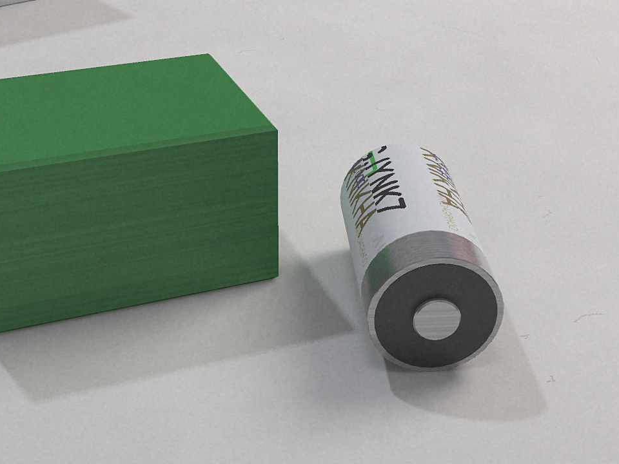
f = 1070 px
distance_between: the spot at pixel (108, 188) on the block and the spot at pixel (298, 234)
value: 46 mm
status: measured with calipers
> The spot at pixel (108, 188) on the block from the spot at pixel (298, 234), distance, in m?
0.046 m
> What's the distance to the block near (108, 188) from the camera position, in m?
0.166 m
